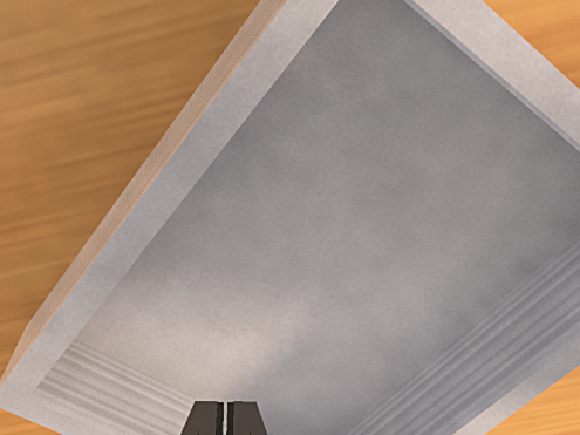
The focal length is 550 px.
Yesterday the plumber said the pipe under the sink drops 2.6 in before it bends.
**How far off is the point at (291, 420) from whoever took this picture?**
around 7.6 in

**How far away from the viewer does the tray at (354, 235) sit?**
around 6.1 in

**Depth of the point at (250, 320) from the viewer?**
around 6.6 in

